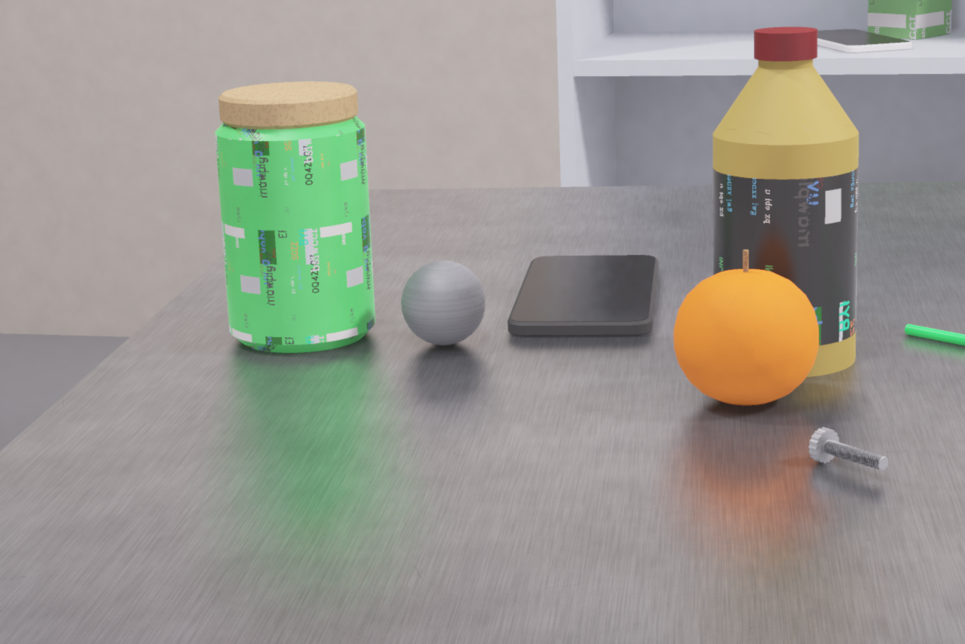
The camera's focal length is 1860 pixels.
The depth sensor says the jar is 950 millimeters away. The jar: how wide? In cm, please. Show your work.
Depth = 95.0 cm (given)
Endpoints: (222, 222), (368, 212)
Apparent span = sqrt((368 - 222)**2 + (222 - 212)**2) = 146 px
Real span = depth * apparent span / focal length = 95.0 * 146 / 1860 = 7.5 cm
